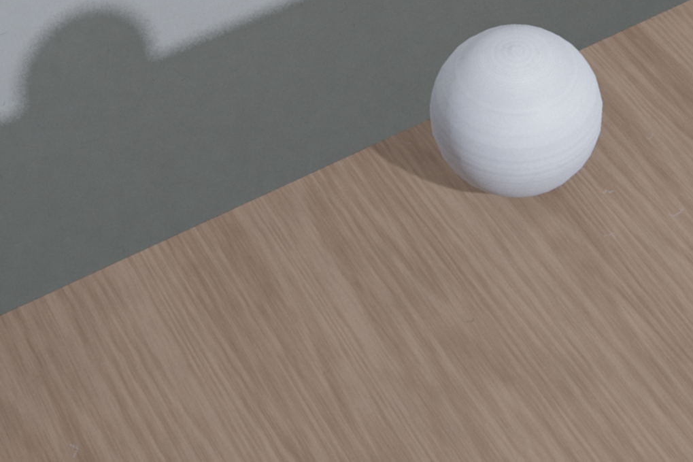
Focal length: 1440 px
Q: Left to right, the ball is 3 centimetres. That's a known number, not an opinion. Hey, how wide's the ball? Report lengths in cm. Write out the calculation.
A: Physical span ~ 3.0 cm (given)
No estimate is needed, so the answer is 3.0 cm.
